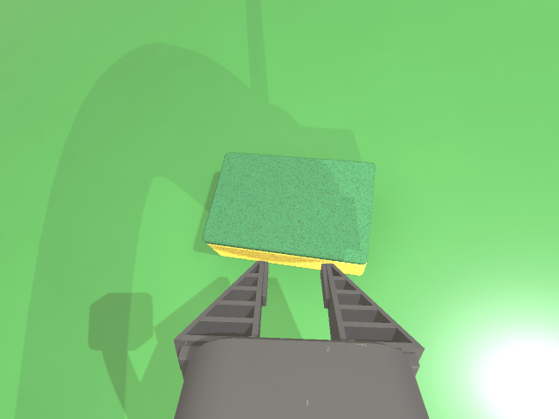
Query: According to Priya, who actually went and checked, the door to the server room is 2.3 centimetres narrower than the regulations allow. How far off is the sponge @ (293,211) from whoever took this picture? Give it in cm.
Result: 22
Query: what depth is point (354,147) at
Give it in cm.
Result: 27.6
